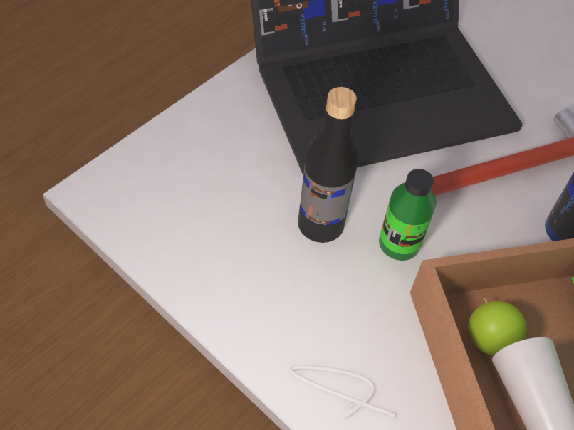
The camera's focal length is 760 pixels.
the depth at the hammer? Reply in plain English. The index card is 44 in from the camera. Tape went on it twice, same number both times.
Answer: Somewhere near 39.9 in.
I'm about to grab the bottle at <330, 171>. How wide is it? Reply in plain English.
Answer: I'd estimate 2.2 in.
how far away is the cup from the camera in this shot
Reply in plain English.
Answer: It's 30.5 in away.
